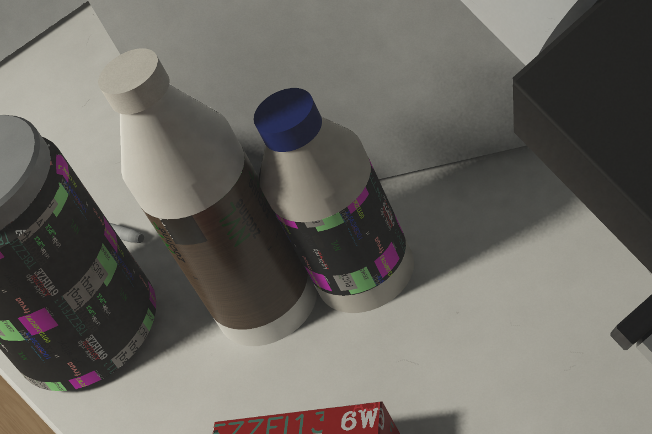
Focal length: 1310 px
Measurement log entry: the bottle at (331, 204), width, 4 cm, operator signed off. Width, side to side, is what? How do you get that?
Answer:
Actual size = 4.0 cm (from the question)
Answer: 4.0 cm
